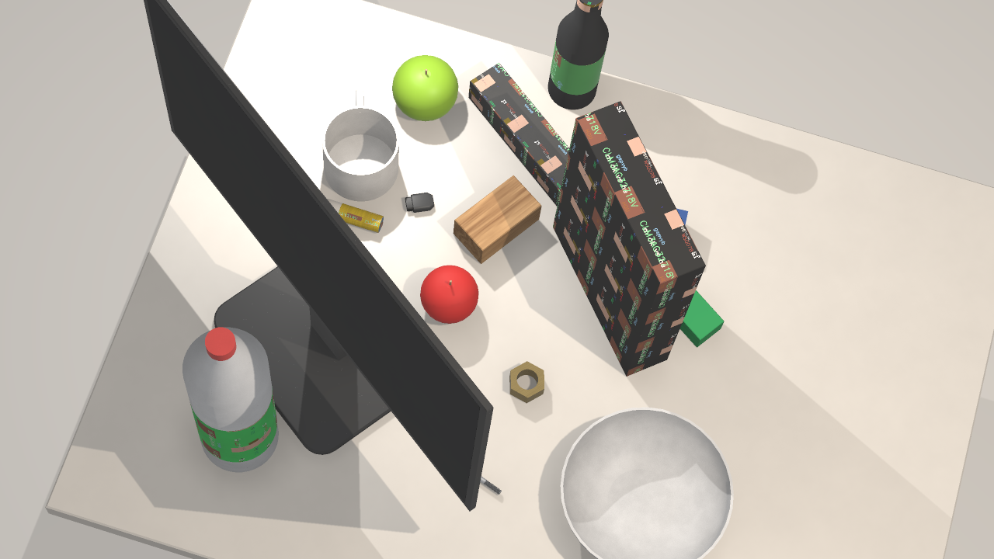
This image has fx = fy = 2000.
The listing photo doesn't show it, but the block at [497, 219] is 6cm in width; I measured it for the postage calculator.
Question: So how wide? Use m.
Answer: 0.06 metres

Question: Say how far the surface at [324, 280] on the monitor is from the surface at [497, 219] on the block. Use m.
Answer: 0.34 metres

